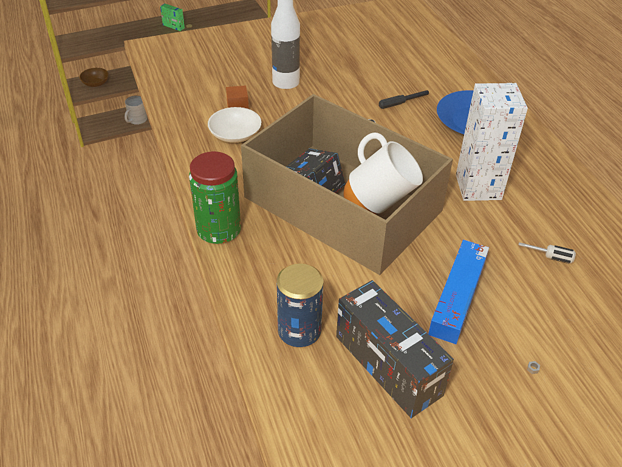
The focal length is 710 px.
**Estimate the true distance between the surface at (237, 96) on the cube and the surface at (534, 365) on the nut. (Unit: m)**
0.785 metres.

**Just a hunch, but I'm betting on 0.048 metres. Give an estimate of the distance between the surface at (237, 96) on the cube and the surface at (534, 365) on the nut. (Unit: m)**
0.785 metres.

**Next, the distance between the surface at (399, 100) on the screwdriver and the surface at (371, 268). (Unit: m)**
0.479 metres.

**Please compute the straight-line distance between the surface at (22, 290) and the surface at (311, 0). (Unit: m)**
2.129 metres.

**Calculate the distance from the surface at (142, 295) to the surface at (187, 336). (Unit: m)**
0.223 metres.

